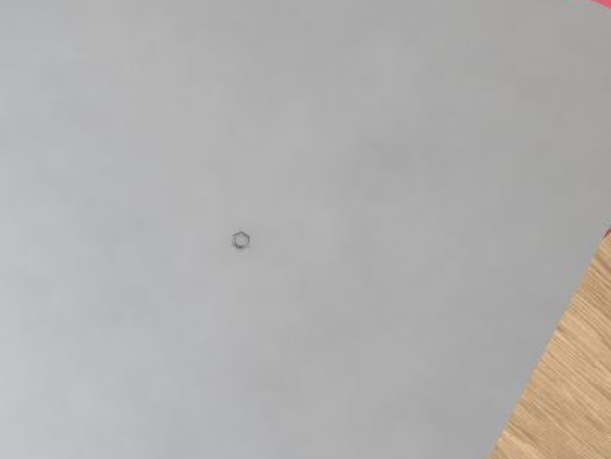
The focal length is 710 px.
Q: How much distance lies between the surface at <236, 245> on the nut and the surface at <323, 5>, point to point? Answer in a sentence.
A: The 3D distance between the surface at <236, 245> on the nut and the surface at <323, 5> comes to 14.1 cm.
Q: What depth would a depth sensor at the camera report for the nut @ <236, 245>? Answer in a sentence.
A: The distance from the camera to the nut @ <236, 245> is 40.7 cm.
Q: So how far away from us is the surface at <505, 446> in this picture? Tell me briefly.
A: The surface at <505, 446> is at a depth of 115 cm.
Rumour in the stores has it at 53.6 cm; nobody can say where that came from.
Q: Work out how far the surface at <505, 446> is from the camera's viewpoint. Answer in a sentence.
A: The distance from the camera to the surface at <505, 446> is 115 cm.
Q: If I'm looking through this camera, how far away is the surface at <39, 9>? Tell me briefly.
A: The depth of the surface at <39, 9> is 38.7 cm.
